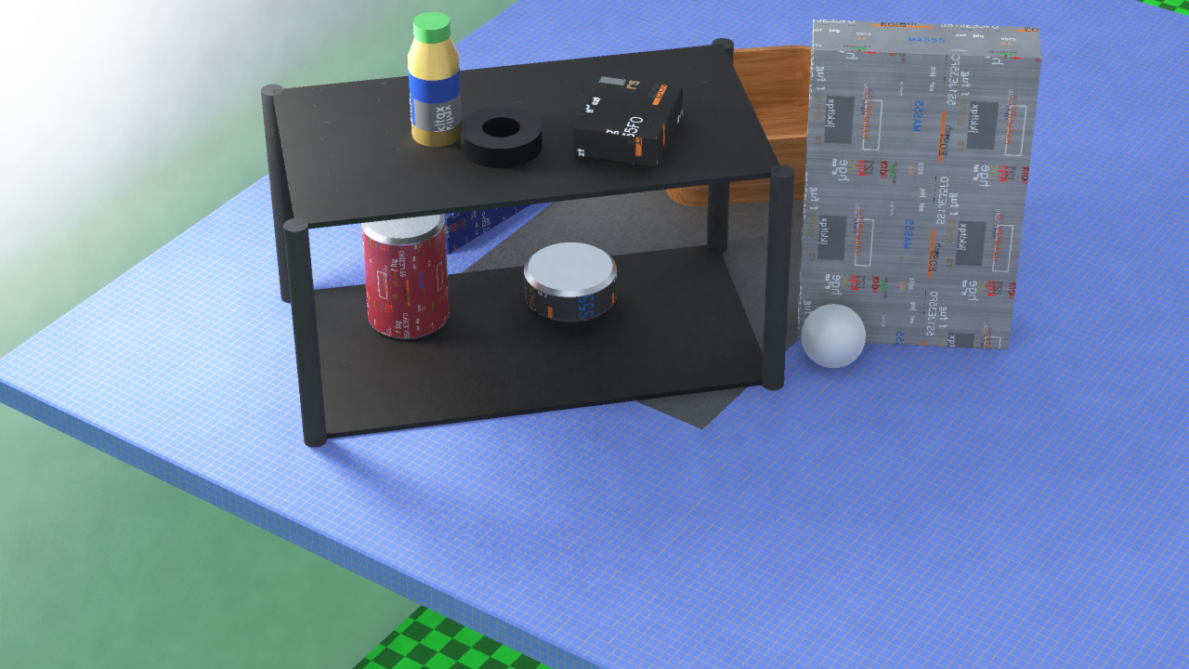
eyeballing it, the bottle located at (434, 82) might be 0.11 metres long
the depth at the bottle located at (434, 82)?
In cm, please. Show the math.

True size ≈ 11.5 cm
Opposite edges: (431, 12), (437, 145)
Size in pixels = √((437 − 431)² + (145 − 12)²) = 133 px
Focal length ≈ 2510 px
Depth = focal length × true size / size in pixels = 2510 × 11.5 / 133 = 217.0 cm
